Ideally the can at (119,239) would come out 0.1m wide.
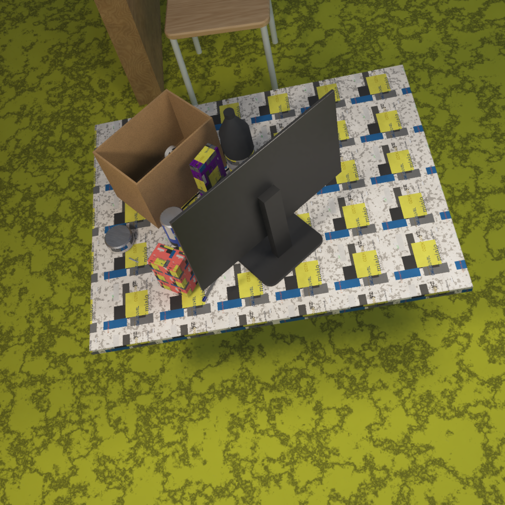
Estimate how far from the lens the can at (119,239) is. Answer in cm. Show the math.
Actual size ≈ 8.3 cm
Edges: (107, 246), (131, 232)
Size in pixels = √((131 − 107)² + (246 − 232)²) = 28 px
Focal length ≈ 690 px
Distance from the camera = focal length × actual size / size in pixels = 690 × 8.3 / 28 = 204.5 cm
